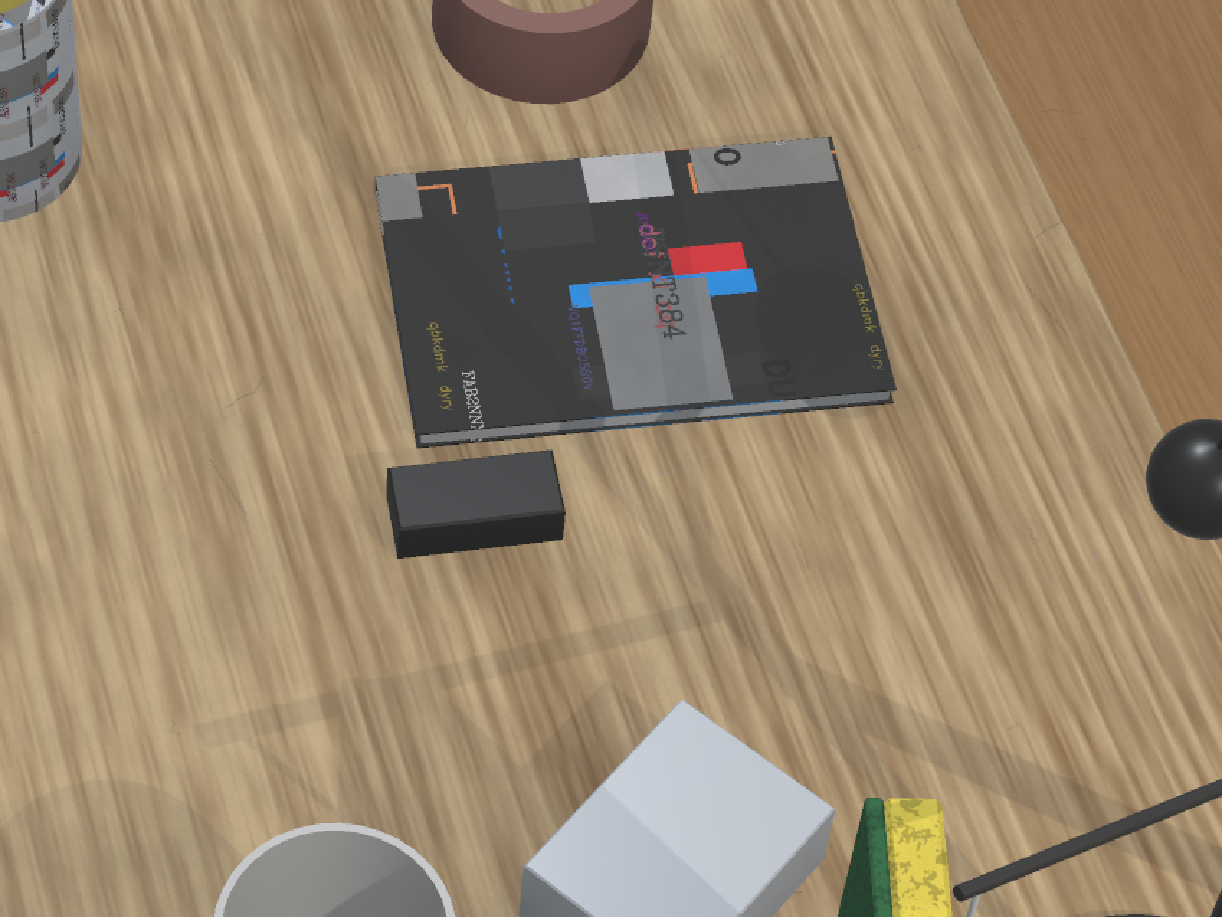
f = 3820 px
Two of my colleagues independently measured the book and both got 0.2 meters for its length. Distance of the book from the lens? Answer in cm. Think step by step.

Actual span = 20.0 cm, as given
Edge pixels: (395, 312), (863, 268)
Apparent span = sqrt((863 - 395)^2 + (312 - 268)^2) = 470 px
Distance from the camera = focal length * actual span / apparent span = 3820 * 20.0 / 470 = 162.6 cm
